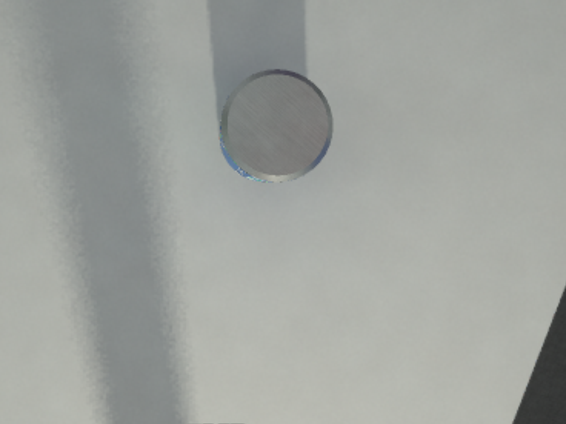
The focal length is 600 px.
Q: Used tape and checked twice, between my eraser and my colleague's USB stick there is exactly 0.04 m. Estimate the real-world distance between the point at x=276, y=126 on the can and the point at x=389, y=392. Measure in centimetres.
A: Roughly 26.2 centimeters
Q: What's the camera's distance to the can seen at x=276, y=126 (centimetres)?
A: Roughly 38.7 centimeters
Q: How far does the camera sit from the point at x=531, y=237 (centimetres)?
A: Roughly 52.7 centimeters
